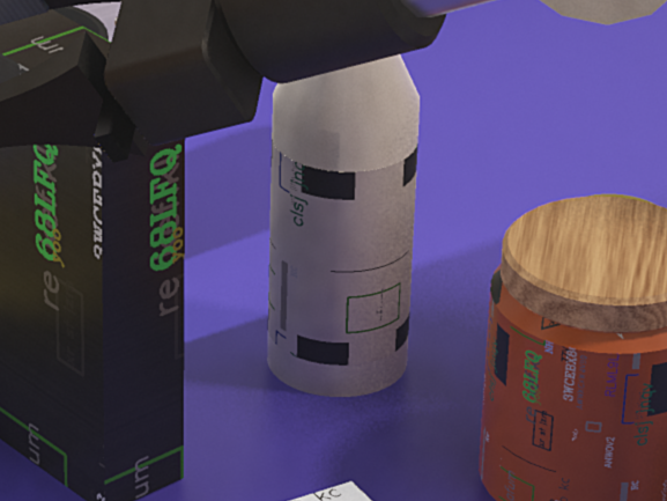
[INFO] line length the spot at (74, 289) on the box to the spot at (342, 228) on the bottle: 4.9 inches
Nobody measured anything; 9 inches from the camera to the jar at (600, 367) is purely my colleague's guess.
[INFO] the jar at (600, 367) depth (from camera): 43.2 inches
